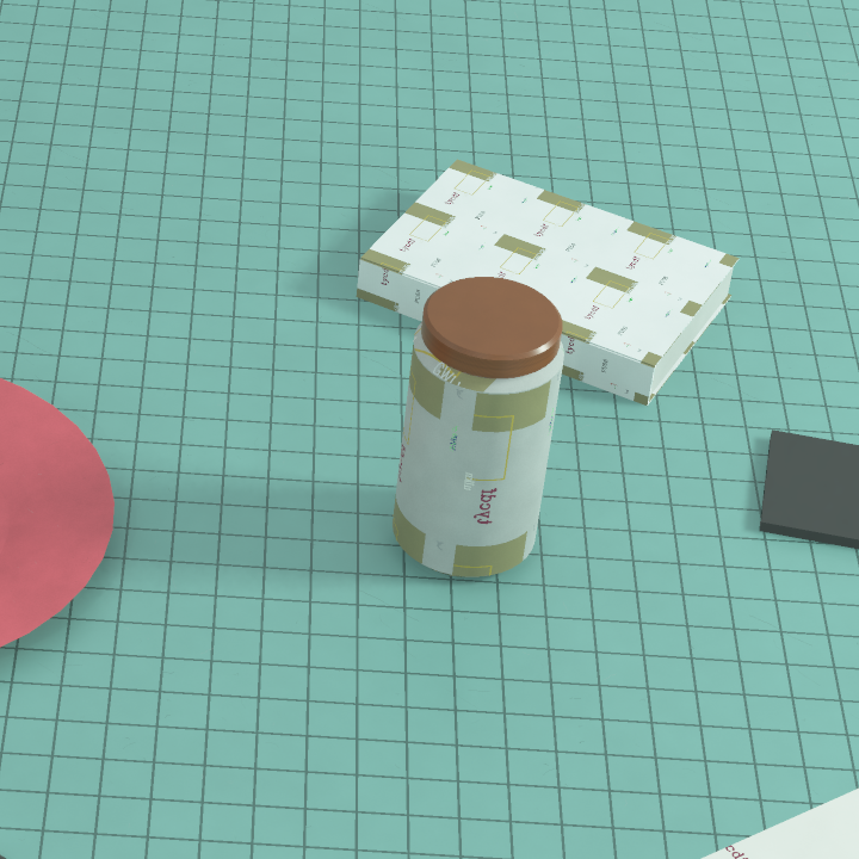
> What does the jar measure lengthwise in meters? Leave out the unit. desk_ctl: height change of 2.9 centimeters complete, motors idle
0.16
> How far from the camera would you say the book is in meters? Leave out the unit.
1.65
